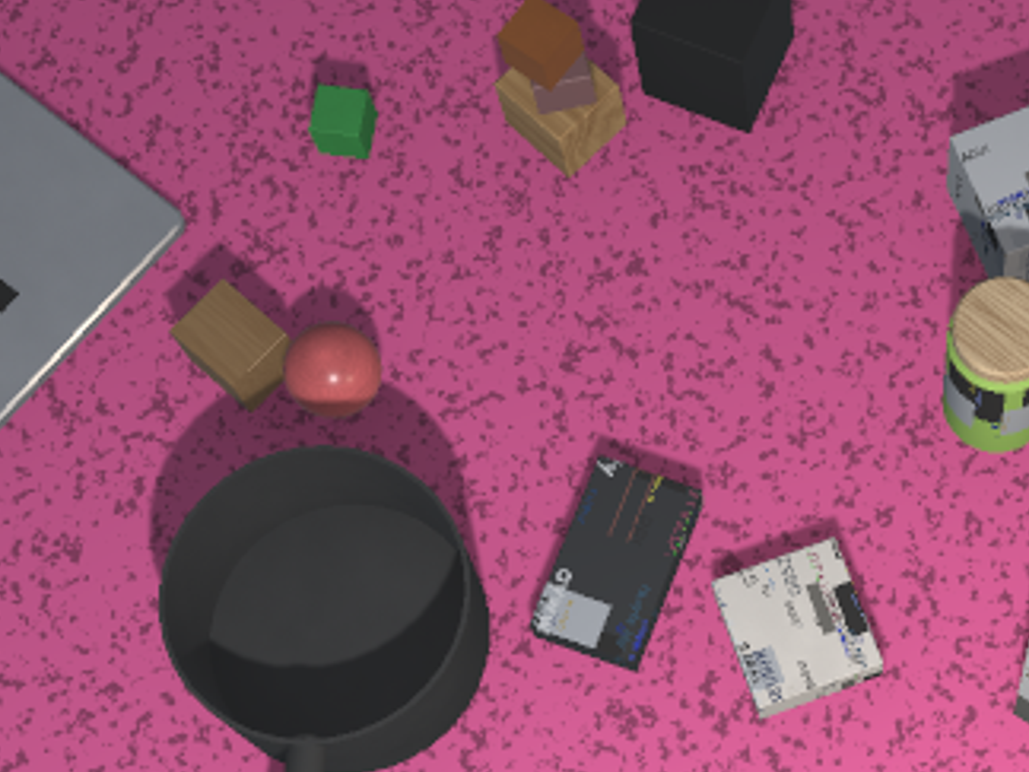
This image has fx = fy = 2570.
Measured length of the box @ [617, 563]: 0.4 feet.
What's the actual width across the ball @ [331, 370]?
0.2 feet
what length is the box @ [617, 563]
0.4 feet
